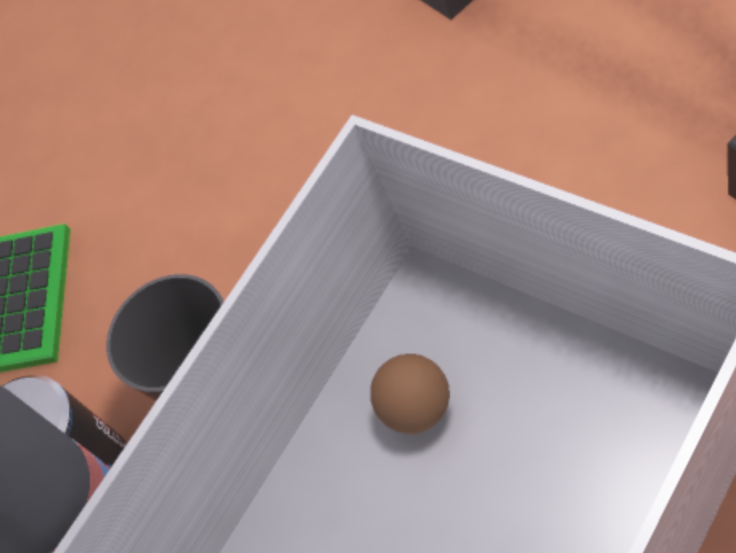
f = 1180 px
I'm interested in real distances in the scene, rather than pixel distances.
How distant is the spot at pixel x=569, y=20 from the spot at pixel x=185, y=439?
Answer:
50 cm
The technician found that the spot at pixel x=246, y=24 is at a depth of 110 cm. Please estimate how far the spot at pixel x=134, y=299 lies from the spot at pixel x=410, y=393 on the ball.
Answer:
21.1 cm
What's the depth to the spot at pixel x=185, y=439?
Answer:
75.8 cm
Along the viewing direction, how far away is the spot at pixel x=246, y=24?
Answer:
110 cm
